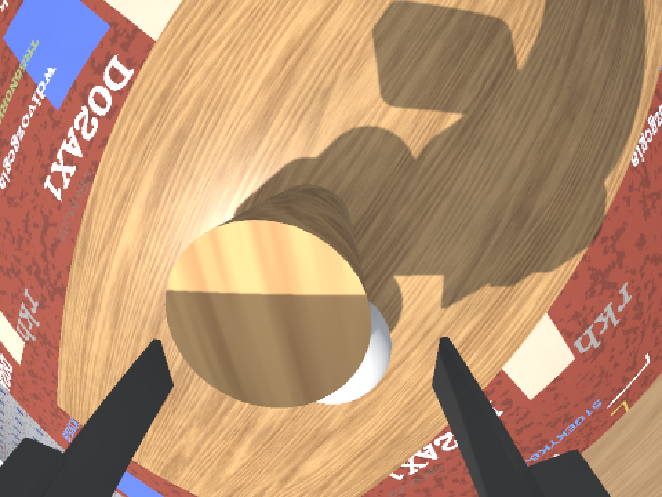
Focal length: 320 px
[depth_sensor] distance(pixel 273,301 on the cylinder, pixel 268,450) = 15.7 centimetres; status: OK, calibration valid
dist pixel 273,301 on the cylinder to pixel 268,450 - 15.7 centimetres
